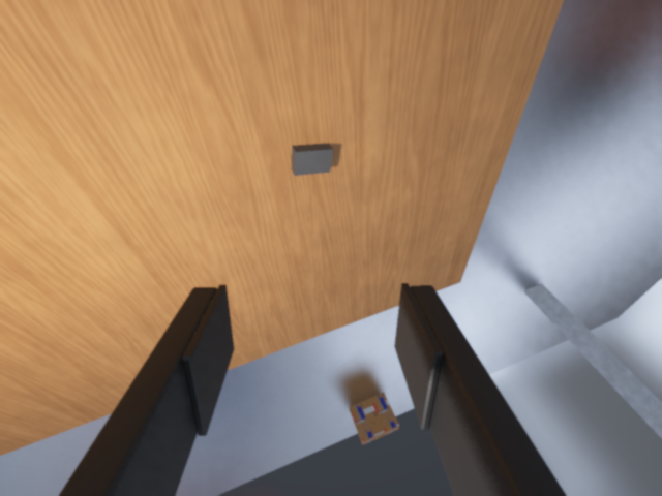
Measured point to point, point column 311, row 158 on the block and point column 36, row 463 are 270.7cm apart.
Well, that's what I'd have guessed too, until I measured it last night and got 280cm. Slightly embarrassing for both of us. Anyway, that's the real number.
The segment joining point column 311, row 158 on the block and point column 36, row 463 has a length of 280cm.
